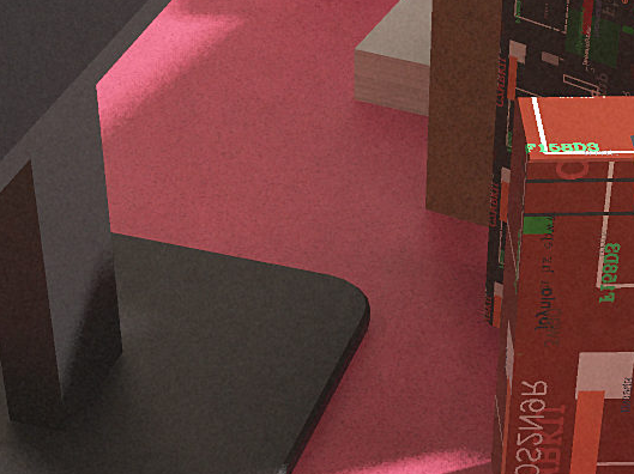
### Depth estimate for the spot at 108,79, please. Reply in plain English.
The range from the camera to the spot at 108,79 is 954 millimetres.

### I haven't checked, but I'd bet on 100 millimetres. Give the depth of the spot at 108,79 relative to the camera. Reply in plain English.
Relative to the camera, the spot at 108,79 sits at a depth of 954 millimetres.

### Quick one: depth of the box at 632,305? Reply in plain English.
Relative to the camera, the box at 632,305 sits at a depth of 602 millimetres.

